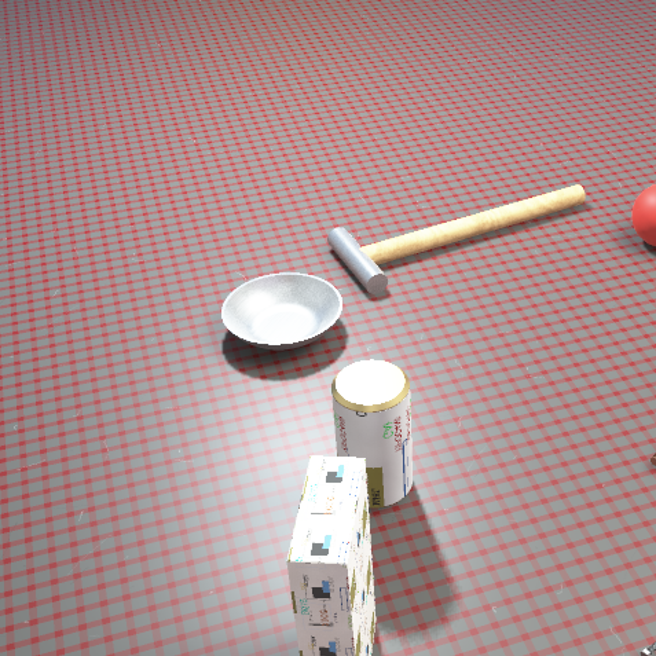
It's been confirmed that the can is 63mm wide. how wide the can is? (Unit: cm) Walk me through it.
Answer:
Actual span = 6.3 cm, as given
Answer: 6.3 cm
